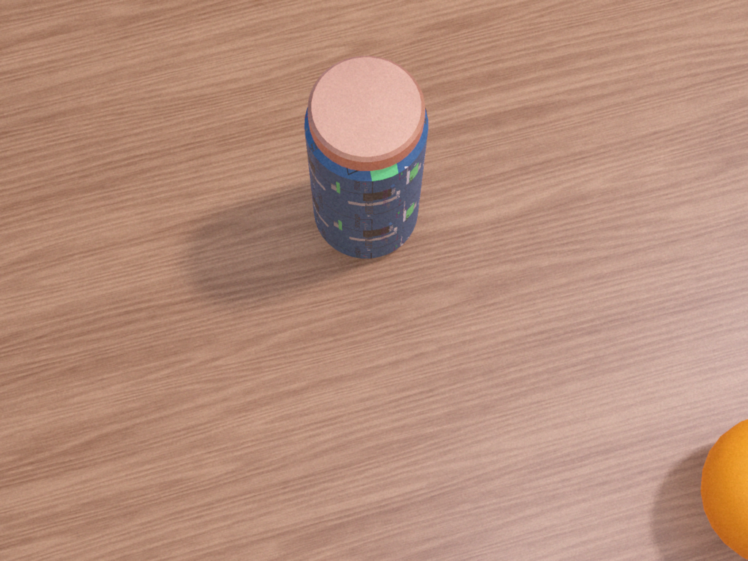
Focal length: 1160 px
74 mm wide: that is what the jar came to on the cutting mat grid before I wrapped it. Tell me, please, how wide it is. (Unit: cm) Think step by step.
Actual size ≈ 7.4 cm (your figure)
No estimate is needed, so the answer is 7.4 cm.
